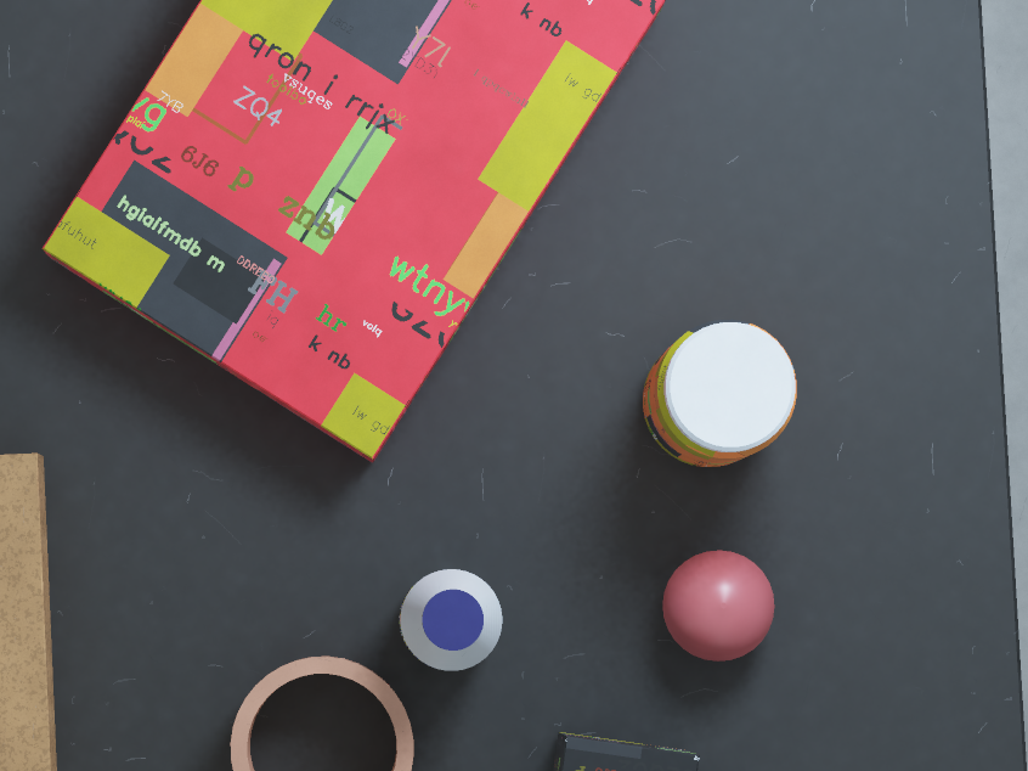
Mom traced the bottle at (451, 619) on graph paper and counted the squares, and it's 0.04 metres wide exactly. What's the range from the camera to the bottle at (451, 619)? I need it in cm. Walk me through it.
Actual size: about 4.0 cm (given)
Edge pixels: (400, 620), (501, 620)
Size in pixels = 501 - 400 = 101 px
Focal length: about 3890 px
Distance from the camera = focal length * actual size / size in pixels = 3890 * 4.0 / 101 = 154.1 cm
